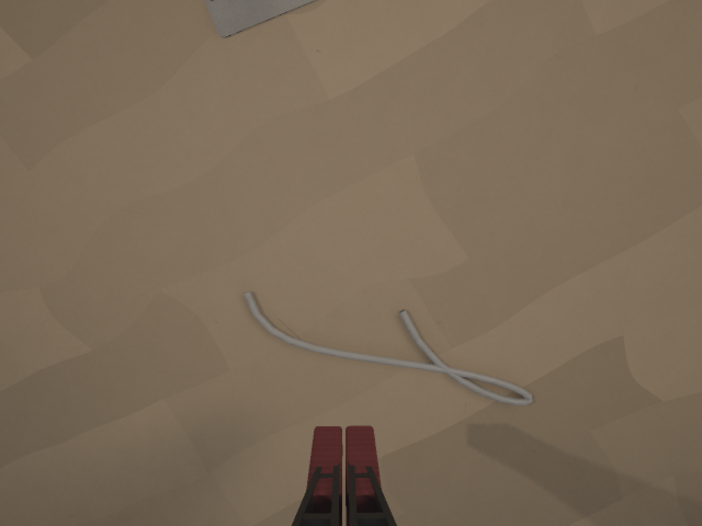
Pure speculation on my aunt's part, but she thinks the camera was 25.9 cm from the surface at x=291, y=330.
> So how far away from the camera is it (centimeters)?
20.7 cm.
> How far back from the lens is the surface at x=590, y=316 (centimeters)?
20.5 cm.
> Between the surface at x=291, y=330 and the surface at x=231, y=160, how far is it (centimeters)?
8.6 cm.
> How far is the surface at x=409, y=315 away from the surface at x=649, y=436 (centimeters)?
14.1 cm.
